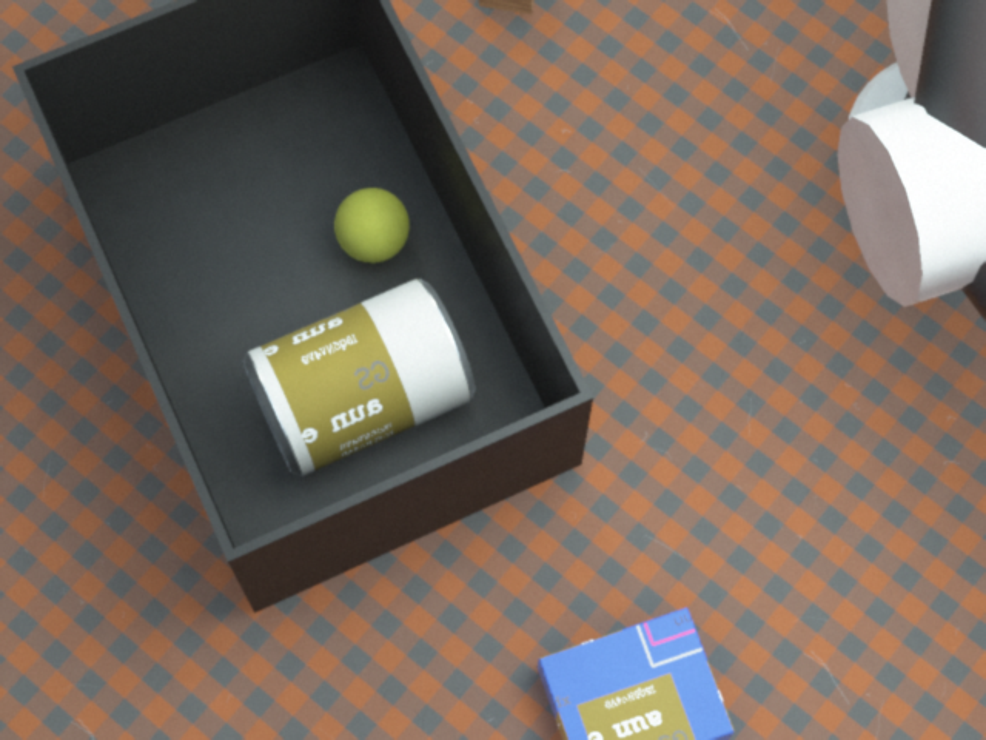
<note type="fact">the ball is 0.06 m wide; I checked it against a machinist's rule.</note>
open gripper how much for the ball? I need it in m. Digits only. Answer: 0.06
